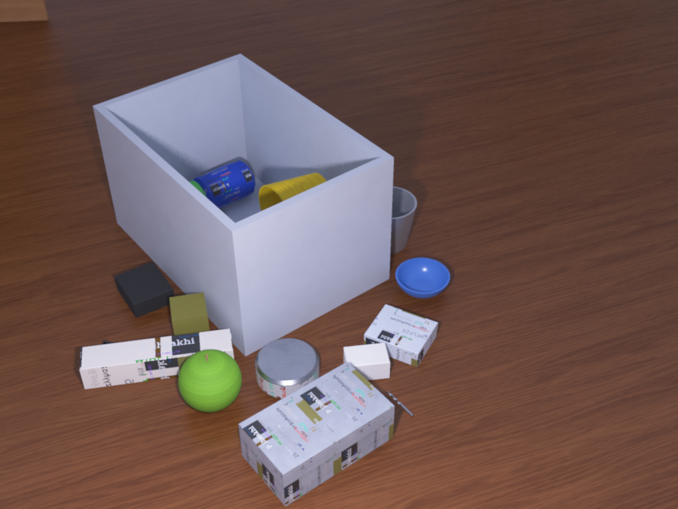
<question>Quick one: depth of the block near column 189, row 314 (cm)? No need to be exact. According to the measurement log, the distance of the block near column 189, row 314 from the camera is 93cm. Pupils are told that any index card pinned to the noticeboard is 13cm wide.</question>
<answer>It's 93cm away.</answer>
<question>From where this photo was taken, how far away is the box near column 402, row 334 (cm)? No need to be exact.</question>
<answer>That's 93cm.</answer>
